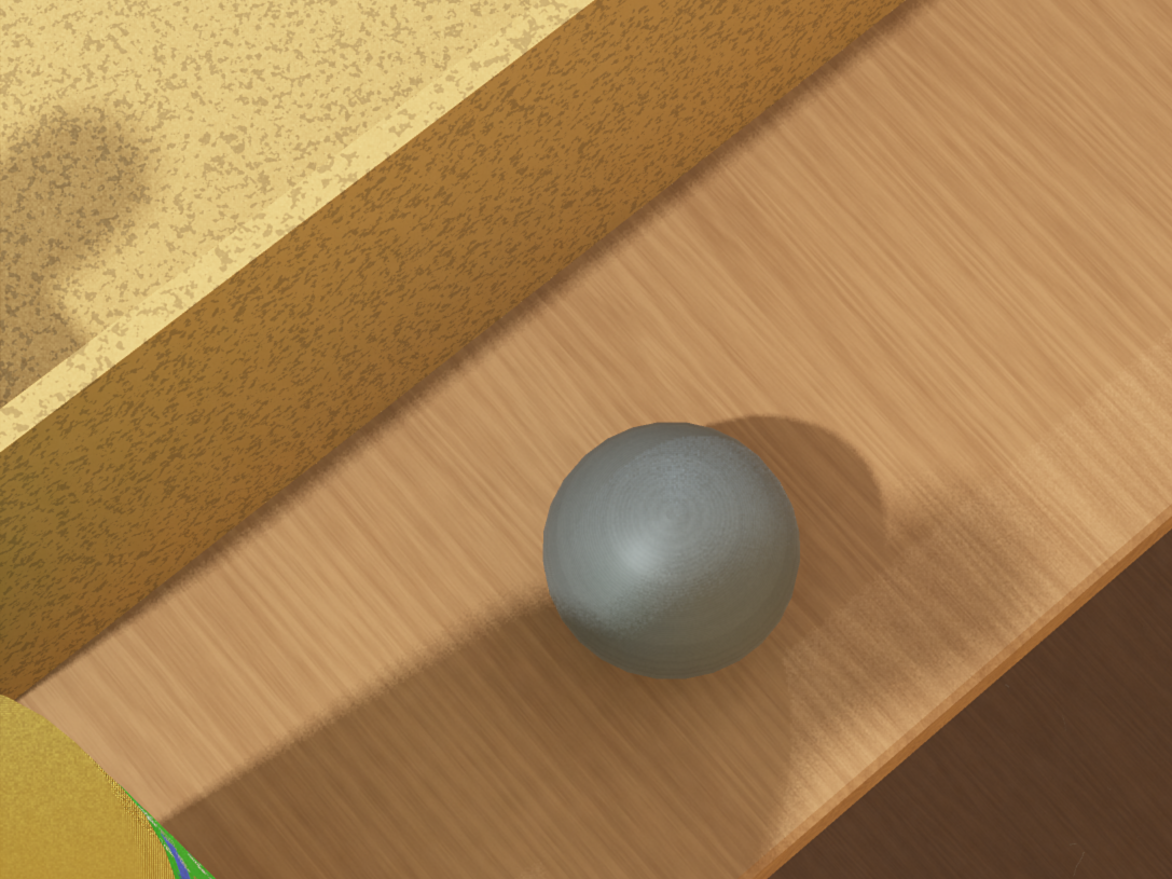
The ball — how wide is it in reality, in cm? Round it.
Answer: I'd say 6 cm.
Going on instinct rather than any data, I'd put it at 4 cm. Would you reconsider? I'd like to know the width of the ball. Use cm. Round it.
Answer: Probably around 6 cm.
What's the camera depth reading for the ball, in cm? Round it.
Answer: It's 54 cm away.
